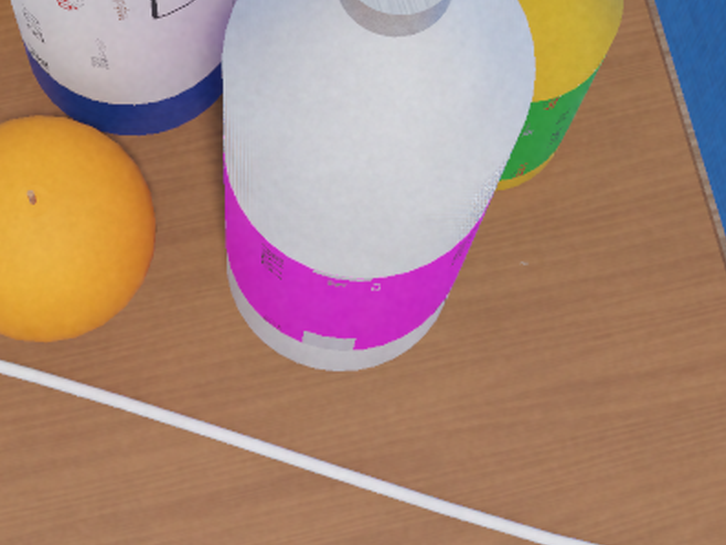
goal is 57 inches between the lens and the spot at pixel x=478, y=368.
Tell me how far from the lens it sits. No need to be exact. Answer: 32 inches.
